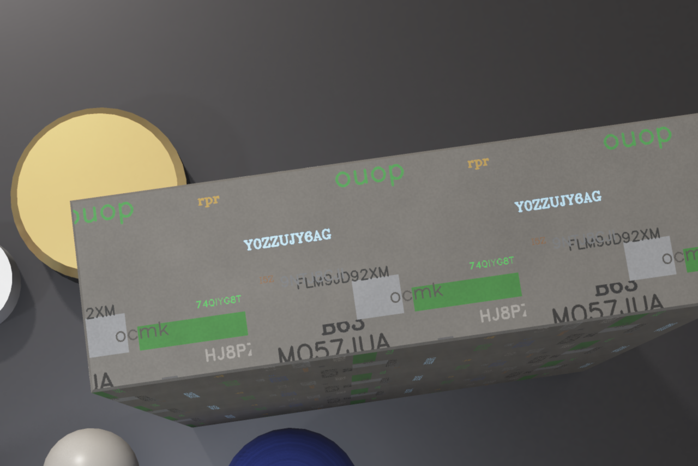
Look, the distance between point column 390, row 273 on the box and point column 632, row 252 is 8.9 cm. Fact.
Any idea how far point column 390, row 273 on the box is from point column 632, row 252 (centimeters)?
8.9 cm
